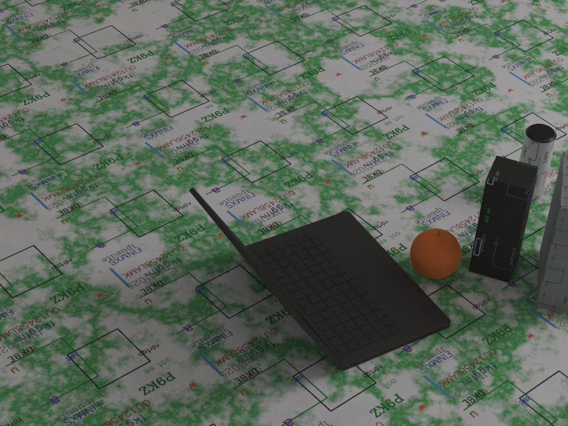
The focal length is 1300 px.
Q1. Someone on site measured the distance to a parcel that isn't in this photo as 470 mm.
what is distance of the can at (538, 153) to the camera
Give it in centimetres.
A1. approximately 221 centimetres

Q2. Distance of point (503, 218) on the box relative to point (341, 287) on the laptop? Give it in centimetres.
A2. approximately 28 centimetres

